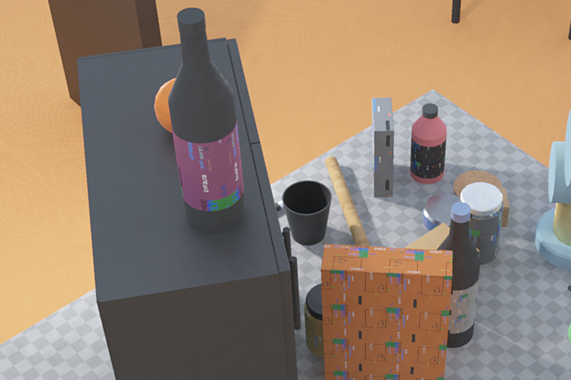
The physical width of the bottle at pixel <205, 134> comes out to 0.07 m.
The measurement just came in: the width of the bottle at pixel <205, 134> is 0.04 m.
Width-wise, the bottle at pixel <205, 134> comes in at 0.04 m.
